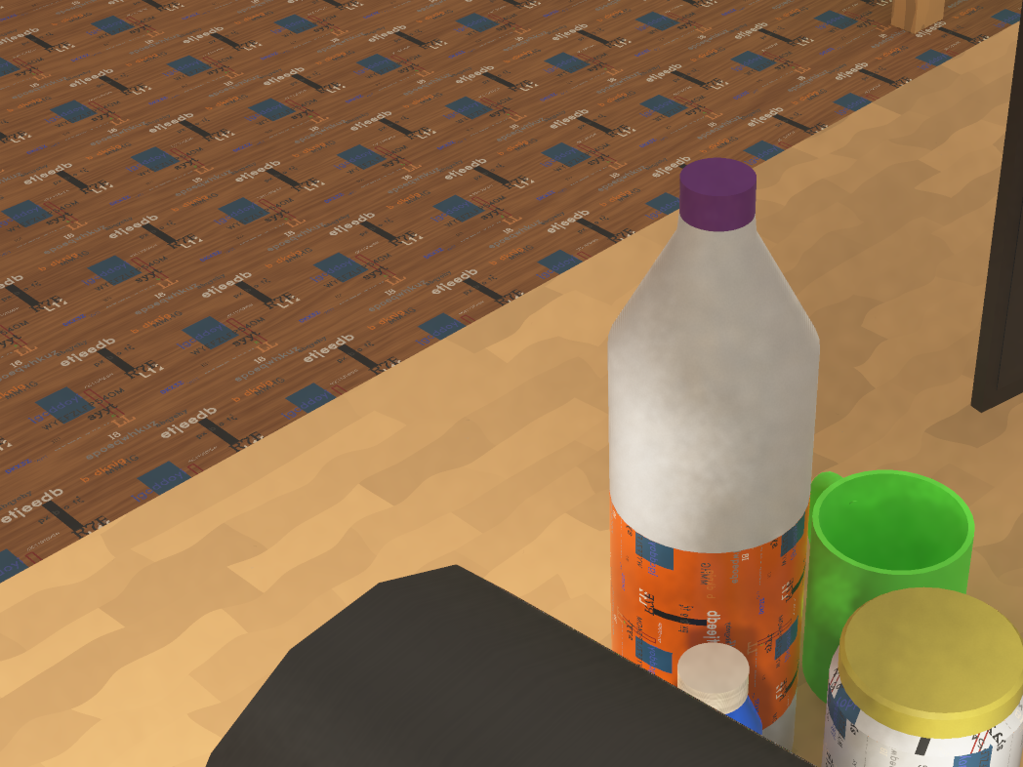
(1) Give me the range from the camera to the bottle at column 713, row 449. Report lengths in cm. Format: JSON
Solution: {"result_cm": 76}
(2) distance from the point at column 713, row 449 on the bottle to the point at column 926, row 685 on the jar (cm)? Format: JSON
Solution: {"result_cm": 13.5}
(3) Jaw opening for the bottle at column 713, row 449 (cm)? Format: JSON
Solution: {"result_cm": 8.5}
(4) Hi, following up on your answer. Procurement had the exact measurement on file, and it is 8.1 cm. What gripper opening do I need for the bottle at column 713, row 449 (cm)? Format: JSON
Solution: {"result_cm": 8.1}
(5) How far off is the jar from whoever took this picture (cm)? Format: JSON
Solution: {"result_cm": 74.6}
